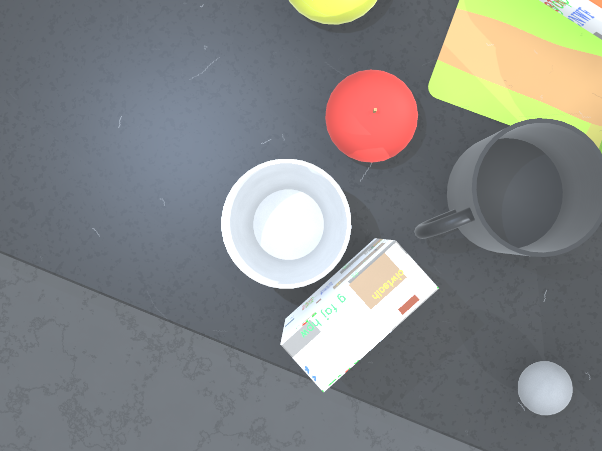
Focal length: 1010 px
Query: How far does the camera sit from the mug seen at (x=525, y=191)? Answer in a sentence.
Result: The depth at the mug seen at (x=525, y=191) is 76.4 centimeters.
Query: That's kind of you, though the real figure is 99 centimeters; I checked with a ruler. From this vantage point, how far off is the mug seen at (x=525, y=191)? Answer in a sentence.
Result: The depth of the mug seen at (x=525, y=191) is 99 centimeters.
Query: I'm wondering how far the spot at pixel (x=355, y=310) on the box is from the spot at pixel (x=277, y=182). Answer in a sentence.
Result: From the spot at pixel (x=355, y=310) on the box to the spot at pixel (x=277, y=182) it is 21.3 centimeters.
